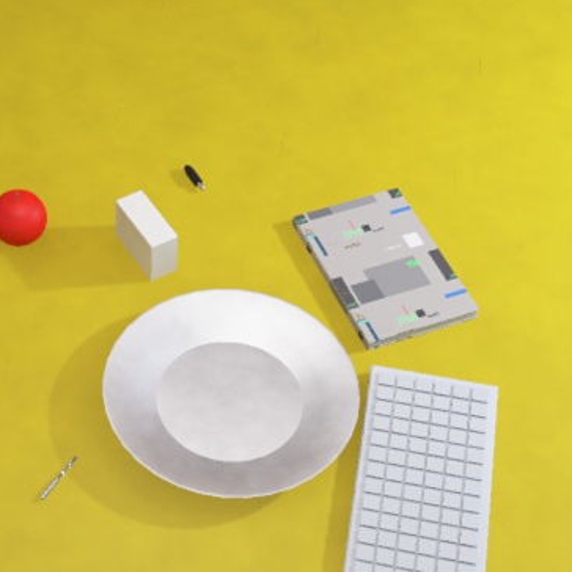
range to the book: 175 cm
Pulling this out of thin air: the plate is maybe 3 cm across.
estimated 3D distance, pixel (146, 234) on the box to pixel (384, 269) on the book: 27 cm
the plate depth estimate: 165 cm
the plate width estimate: 26 cm
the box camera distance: 173 cm
